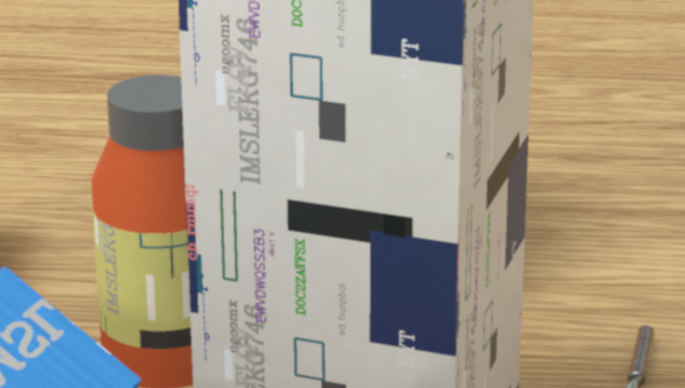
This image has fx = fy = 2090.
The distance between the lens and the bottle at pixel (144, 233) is 65.2cm.
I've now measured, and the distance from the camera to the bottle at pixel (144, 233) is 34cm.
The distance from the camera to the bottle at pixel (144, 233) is 34cm.
